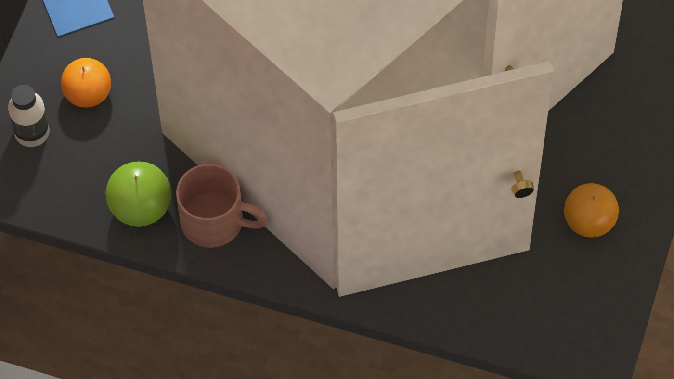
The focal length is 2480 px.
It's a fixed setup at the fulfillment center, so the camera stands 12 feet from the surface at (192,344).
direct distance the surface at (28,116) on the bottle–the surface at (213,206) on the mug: 0.8 feet.
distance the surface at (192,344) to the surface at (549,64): 3.7 feet.
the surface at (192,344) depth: 12 feet.
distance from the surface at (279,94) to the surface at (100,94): 1.5 feet.
